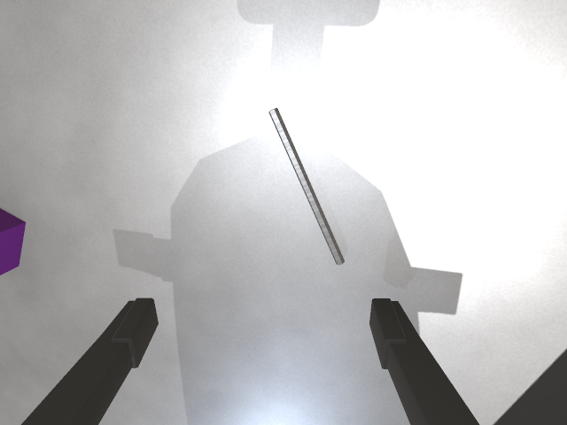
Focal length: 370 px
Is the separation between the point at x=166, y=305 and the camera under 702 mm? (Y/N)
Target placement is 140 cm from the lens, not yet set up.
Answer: Y
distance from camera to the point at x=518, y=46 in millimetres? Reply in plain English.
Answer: The point at x=518, y=46 is at a depth of 105 mm.
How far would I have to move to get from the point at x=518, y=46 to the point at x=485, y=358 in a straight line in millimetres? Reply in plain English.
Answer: The Euclidean distance from the point at x=518, y=46 to the point at x=485, y=358 measures 107 mm.
